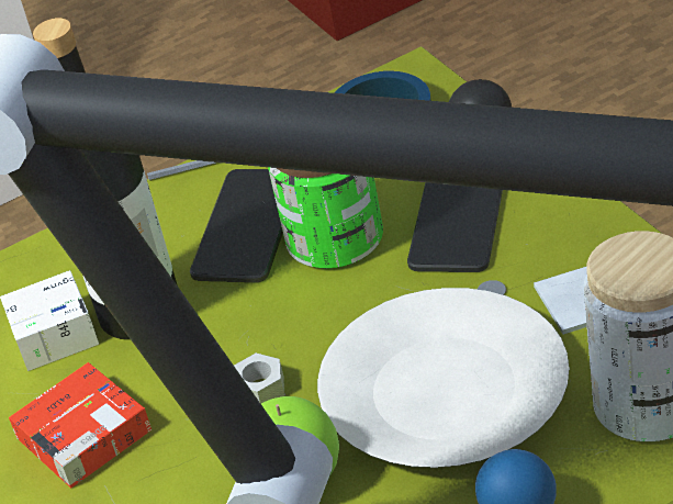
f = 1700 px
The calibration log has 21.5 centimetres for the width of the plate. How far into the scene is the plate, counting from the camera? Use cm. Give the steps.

Actual span ≈ 21.5 cm (from the question)
Edges: (318, 377), (567, 377)
Apparent span = 567 - 318 = 249 px
Depth = focal length * actual span / apparent span = 1700 * 21.5 / 249 = 146.8 cm
